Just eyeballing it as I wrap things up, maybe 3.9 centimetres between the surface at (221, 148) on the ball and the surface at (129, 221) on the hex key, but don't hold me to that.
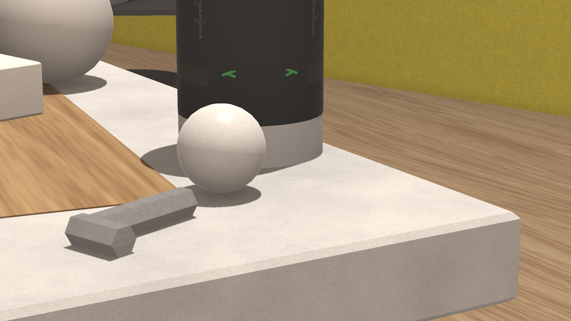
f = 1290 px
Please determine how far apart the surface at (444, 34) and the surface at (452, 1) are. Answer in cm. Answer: 10.7
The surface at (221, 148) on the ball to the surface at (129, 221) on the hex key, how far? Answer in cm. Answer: 4.5
